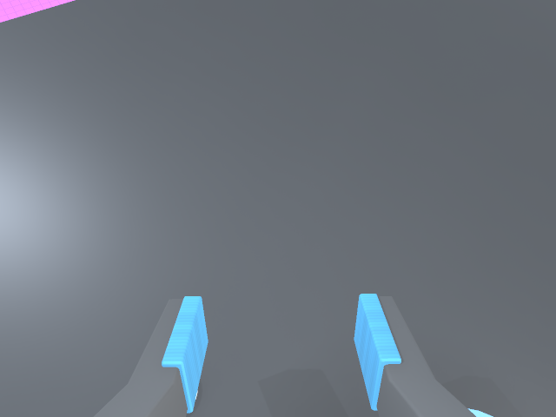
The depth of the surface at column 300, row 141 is 0.192 metres.
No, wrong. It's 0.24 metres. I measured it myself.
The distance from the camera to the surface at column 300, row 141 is 0.24 metres.
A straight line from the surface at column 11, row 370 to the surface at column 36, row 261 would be 0.055 metres long.
